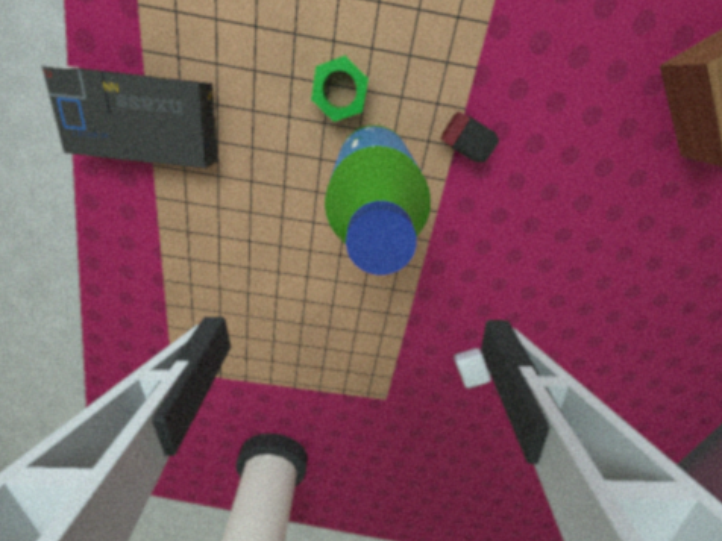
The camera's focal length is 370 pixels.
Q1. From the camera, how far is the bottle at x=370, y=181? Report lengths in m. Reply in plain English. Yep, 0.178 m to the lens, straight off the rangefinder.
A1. The camera is separated from the bottle at x=370, y=181 by 0.178 m.

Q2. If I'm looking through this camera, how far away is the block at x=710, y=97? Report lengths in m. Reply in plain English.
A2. The depth of the block at x=710, y=97 is 0.252 m.

